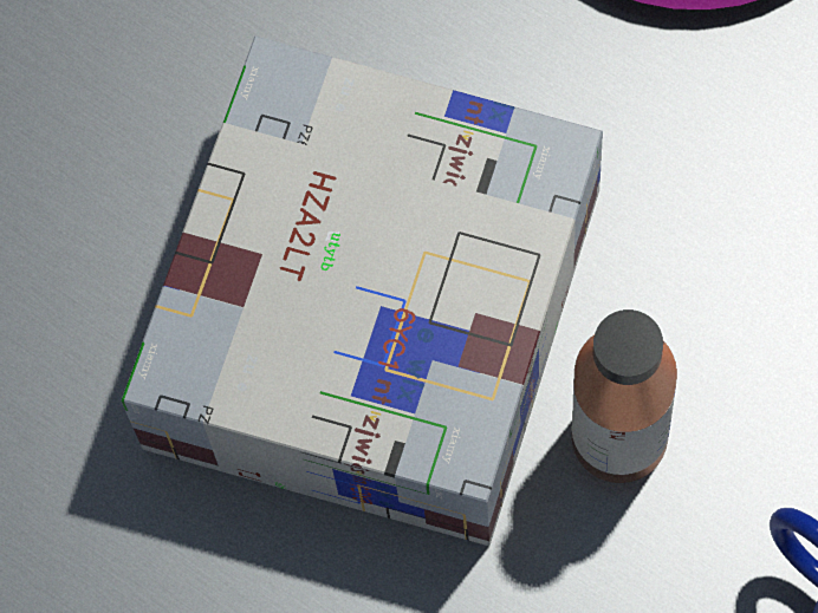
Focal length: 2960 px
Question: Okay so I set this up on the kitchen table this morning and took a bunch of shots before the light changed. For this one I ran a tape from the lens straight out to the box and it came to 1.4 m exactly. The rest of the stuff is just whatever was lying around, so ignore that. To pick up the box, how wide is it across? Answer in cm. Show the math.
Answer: Depth ≈ 140.0 cm, as given
Edge pixels: (184, 232), (551, 345)
Span in pixels = √((551 - 184)² + (345 - 232)²) = 384 px
True span = depth × span in pixels / focal length = 140.0 × 384 / 2960 = 18.2 cm
